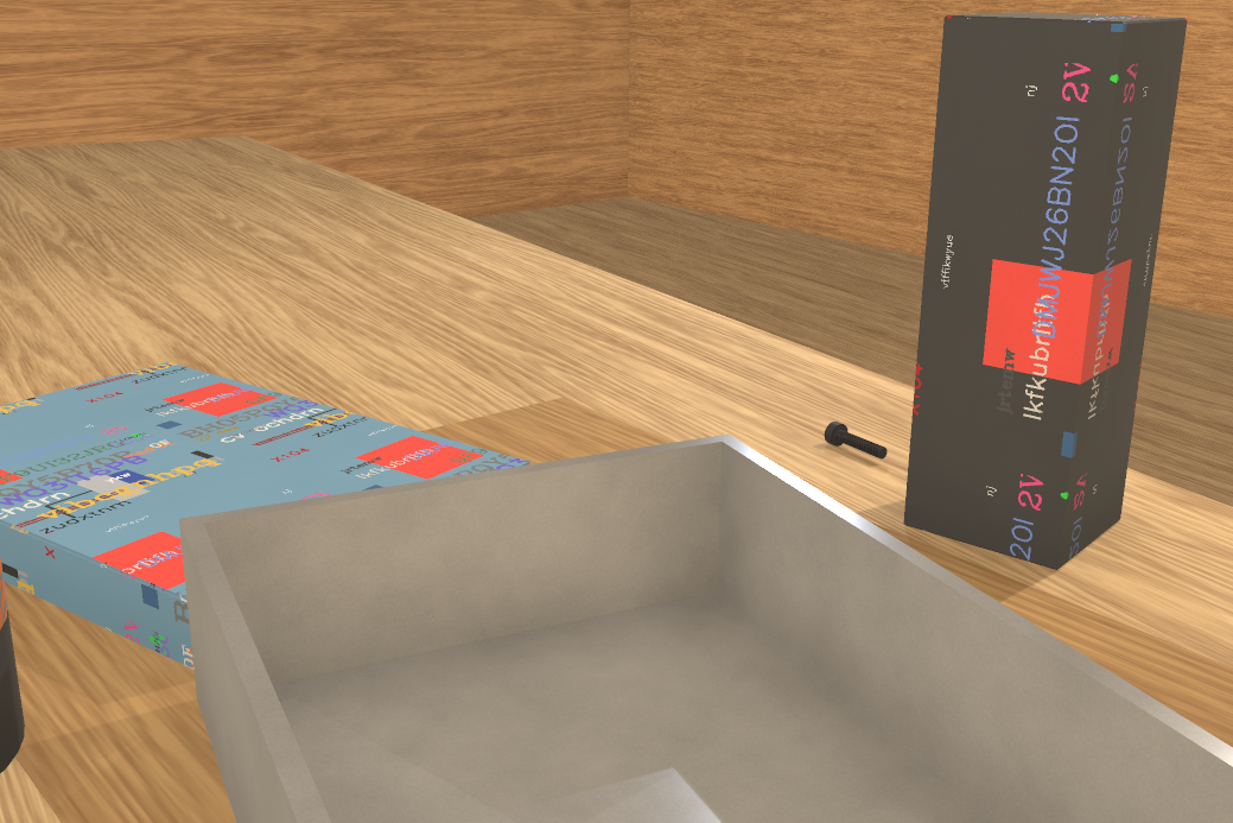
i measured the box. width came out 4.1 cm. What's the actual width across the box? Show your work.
Actual size ≈ 4.1 cm (your figure)
So the width is 4.1 cm.
